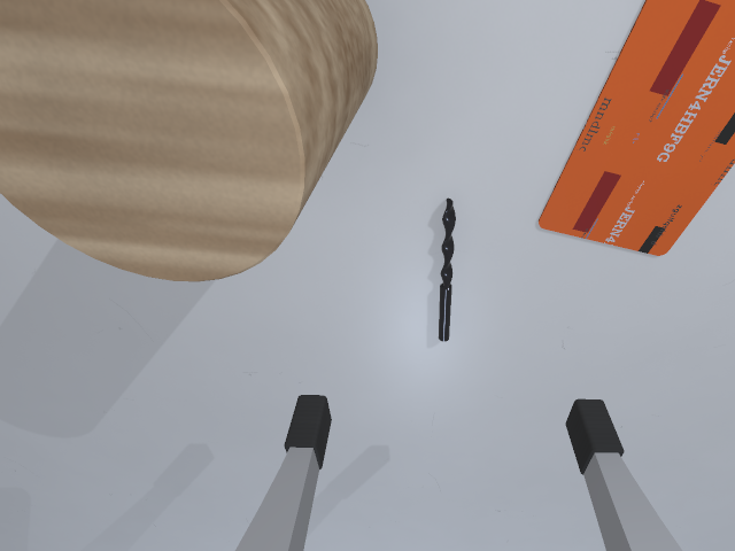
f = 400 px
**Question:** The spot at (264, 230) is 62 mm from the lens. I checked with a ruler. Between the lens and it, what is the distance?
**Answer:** It's 62 mm away.

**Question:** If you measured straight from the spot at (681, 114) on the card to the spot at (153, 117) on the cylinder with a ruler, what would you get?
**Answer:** I get 144 mm.

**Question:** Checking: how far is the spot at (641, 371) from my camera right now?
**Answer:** That's 186 mm.

